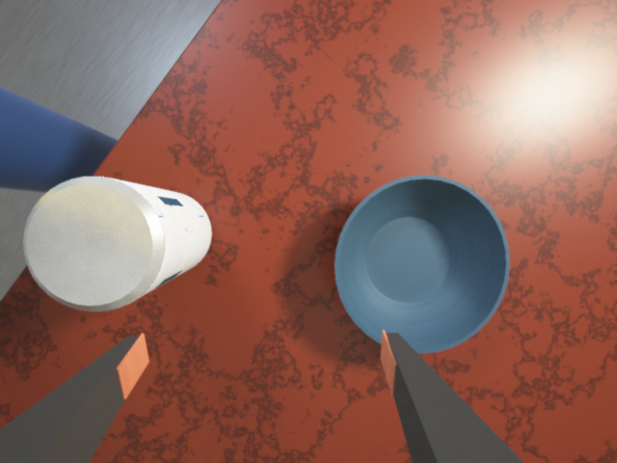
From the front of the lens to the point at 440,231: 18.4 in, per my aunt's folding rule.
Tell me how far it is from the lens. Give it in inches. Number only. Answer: 18.4
